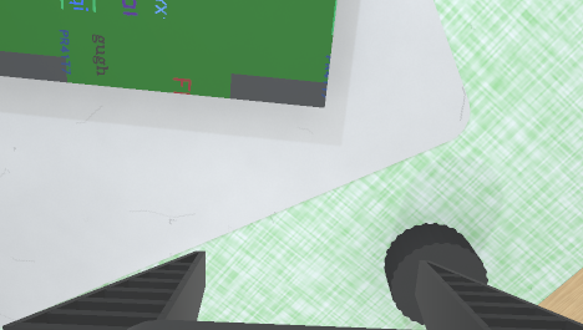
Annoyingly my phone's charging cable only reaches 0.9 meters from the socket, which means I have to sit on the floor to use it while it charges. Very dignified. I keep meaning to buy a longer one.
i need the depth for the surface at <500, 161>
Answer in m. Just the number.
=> 0.222
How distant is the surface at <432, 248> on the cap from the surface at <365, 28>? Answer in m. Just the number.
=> 0.099
